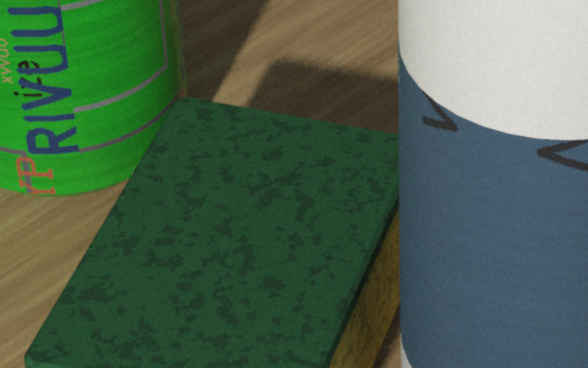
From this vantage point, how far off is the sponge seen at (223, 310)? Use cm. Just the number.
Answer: 45.8
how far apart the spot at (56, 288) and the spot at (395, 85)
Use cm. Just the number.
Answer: 11.4
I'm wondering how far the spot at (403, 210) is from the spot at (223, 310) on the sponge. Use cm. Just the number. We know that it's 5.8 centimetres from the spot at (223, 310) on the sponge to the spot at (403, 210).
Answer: 5.8
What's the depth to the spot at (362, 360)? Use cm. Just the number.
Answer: 47.7
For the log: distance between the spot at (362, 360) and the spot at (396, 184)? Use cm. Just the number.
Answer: 4
